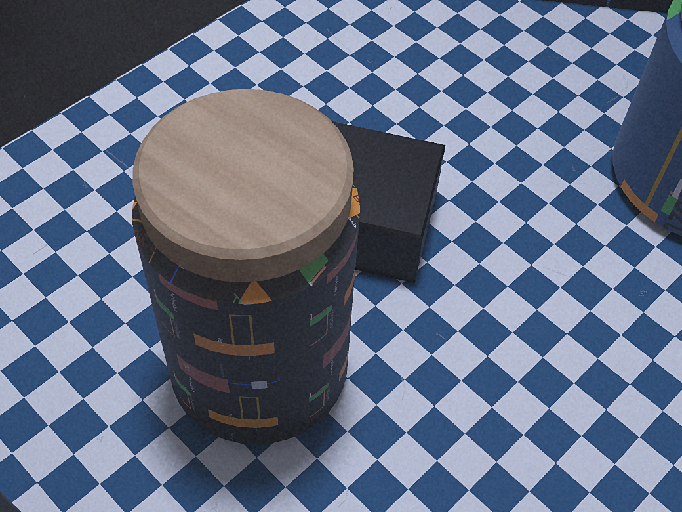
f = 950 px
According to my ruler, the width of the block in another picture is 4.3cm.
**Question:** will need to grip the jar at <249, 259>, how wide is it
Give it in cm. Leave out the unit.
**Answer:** 6.3

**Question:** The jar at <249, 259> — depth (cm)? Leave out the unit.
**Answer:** 25.4

